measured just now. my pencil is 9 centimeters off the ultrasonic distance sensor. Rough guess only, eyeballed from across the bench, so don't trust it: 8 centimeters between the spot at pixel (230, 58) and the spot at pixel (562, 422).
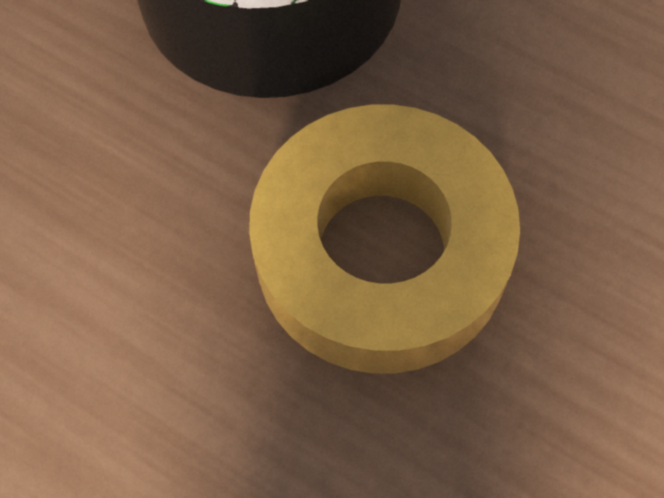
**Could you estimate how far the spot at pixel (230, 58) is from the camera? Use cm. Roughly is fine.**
25 centimeters

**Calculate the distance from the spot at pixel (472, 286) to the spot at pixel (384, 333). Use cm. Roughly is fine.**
2 centimeters

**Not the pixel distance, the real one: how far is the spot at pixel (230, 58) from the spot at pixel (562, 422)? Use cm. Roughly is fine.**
12 centimeters

